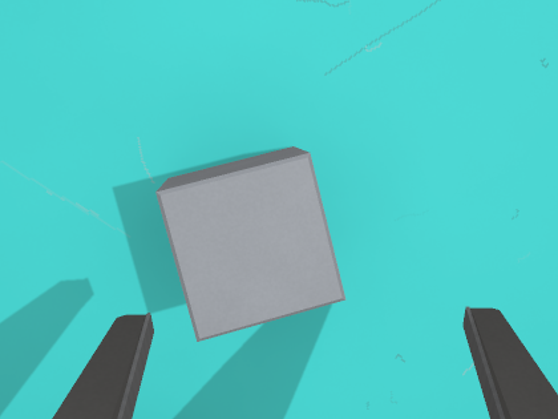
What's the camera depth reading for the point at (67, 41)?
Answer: 17.4cm
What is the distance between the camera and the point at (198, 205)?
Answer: 14.7cm
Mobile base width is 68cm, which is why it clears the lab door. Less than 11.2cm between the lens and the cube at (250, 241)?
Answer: no
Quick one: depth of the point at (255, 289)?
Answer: 15.1cm
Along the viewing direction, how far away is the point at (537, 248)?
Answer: 19.4cm
